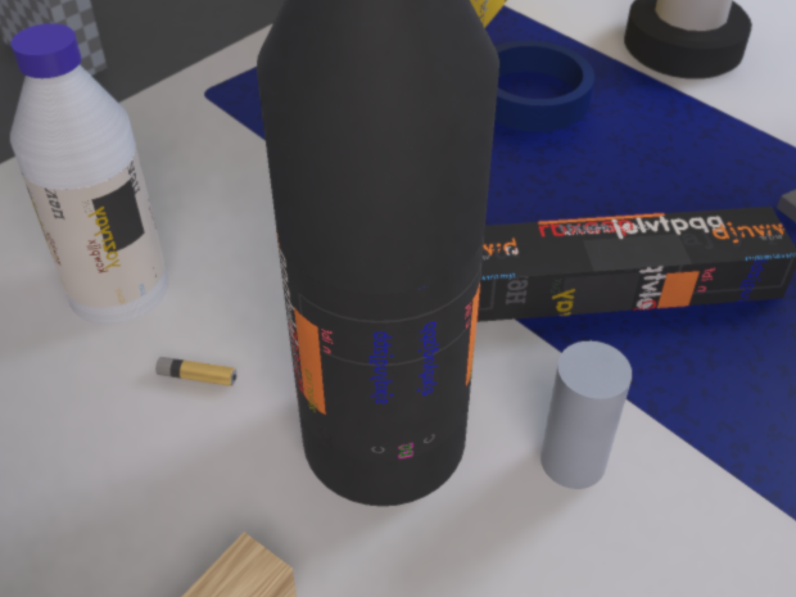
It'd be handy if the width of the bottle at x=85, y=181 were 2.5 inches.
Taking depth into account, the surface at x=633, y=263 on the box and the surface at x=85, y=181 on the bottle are 12.2 inches apart.
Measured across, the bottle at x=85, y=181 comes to 2.3 inches.
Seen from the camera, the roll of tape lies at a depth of 29.3 inches.
